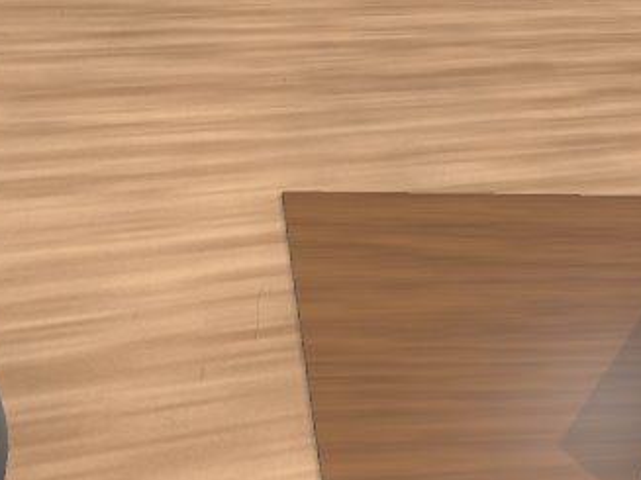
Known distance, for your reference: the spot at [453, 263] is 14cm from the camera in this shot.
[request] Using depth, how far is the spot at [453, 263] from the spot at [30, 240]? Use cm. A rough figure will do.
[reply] 8
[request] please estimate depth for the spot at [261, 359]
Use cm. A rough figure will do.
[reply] 12
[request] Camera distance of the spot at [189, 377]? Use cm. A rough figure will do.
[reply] 12
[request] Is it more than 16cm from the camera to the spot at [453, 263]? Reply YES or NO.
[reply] NO
